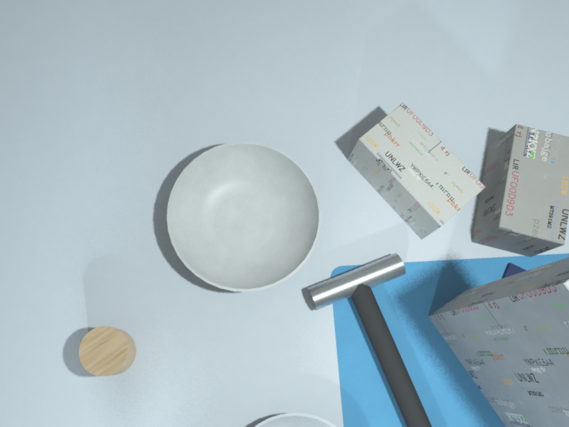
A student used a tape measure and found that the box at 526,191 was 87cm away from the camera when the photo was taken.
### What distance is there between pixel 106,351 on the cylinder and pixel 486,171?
64.2cm

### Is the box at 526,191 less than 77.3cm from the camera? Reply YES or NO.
NO

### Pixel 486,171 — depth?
97.1cm

